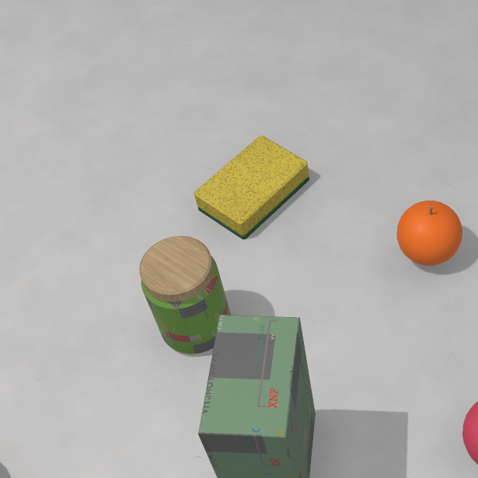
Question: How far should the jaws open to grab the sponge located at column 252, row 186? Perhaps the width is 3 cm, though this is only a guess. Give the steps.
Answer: Depth ≈ 89.5 cm
Opposite edges: (230, 161), (275, 210)
Span in the image = √((275 - 230)² + (210 - 161)²) = 67 px
Focal length ≈ 850 px
Physical span = depth × span in the image / focal length = 89.5 × 67 / 850 = 7.1 cm
